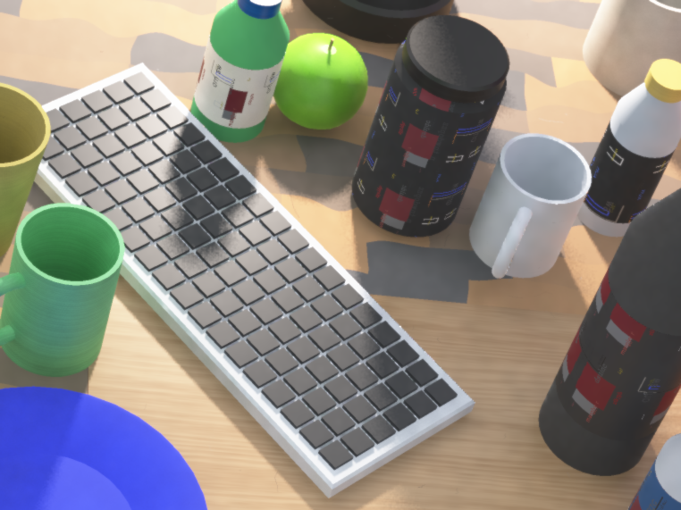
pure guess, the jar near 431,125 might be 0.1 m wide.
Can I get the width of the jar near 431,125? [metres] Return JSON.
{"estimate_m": 0.08}
